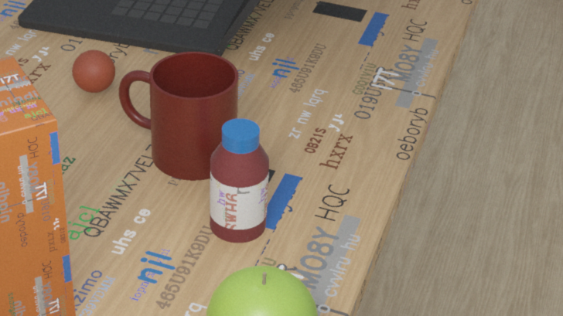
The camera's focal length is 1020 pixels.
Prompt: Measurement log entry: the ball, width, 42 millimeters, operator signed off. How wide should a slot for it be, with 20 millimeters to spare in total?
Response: 62 millimeters

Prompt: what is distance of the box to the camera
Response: 682 millimeters

